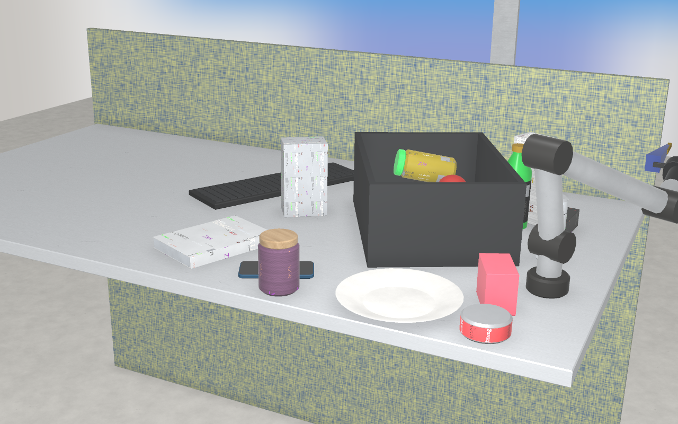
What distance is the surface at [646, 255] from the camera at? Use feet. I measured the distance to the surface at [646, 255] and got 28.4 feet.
28.4 feet
